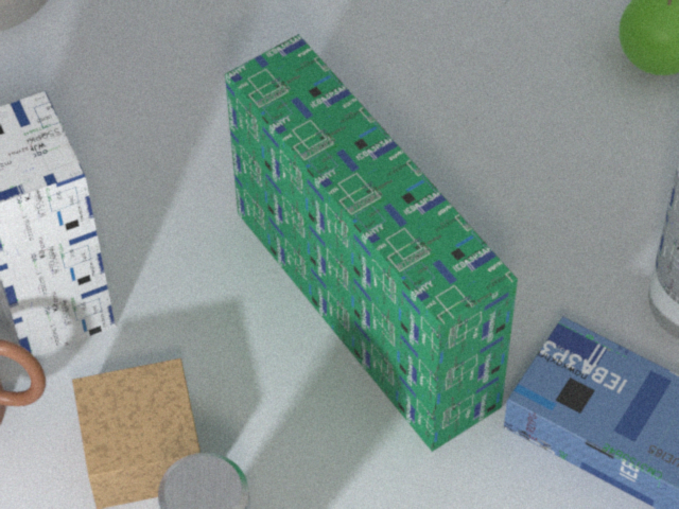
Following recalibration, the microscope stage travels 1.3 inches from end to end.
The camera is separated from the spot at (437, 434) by 50.3 inches.
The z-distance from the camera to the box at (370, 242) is 46.9 inches.
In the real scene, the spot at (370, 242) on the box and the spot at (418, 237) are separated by 1.2 inches, point to point.
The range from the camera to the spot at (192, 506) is 44.3 inches.
